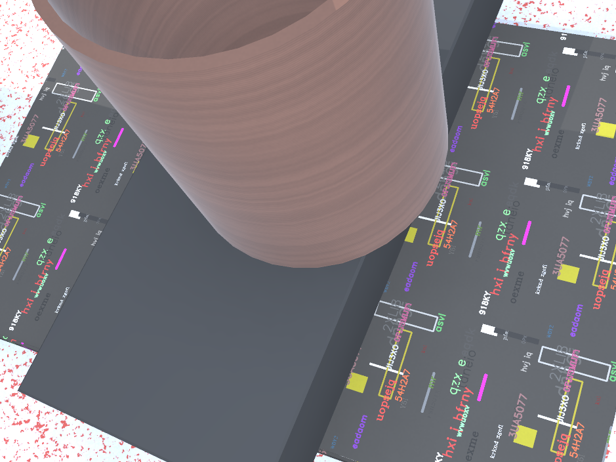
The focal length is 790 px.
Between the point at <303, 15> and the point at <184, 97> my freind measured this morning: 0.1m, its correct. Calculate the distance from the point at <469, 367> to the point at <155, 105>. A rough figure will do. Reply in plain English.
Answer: The straight-line distance between the point at <469, 367> and the point at <155, 105> is 0.13m.
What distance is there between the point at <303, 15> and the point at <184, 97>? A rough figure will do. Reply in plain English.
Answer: The point at <303, 15> and the point at <184, 97> are 0.1m apart.
